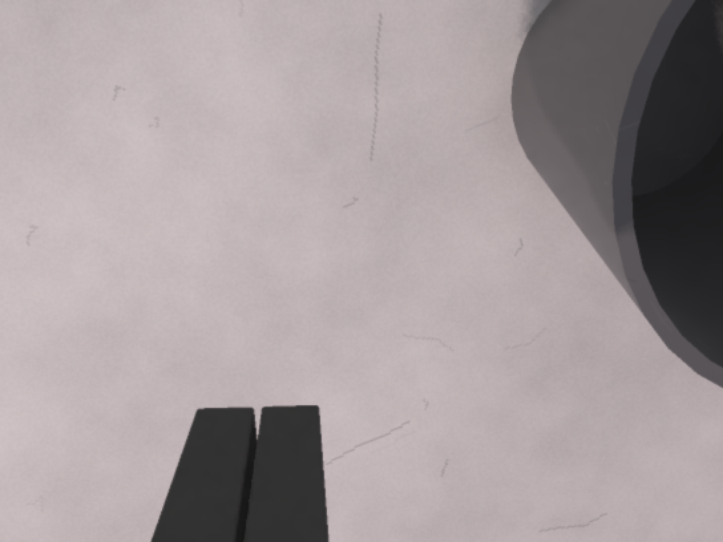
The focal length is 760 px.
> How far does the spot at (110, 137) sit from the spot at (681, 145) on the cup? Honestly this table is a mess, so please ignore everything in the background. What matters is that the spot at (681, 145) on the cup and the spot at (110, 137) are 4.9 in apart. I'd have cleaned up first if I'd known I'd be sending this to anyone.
I'll go with the given 4.9 in.
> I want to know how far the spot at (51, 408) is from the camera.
6.9 in from the camera.
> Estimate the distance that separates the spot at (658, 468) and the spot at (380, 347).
3.4 in
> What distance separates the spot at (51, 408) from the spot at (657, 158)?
I get 5.9 in.
